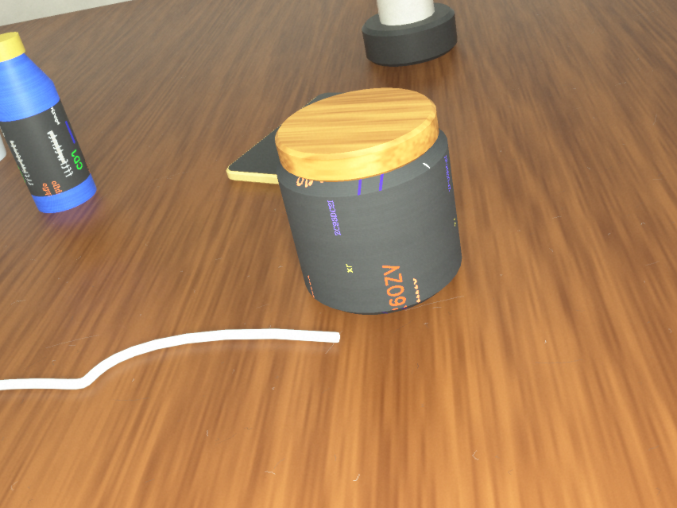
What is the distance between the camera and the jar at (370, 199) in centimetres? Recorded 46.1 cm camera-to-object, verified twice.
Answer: 46.1 cm
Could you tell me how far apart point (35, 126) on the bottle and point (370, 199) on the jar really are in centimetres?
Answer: 42 cm
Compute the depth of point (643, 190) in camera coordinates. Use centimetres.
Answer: 58.7 cm
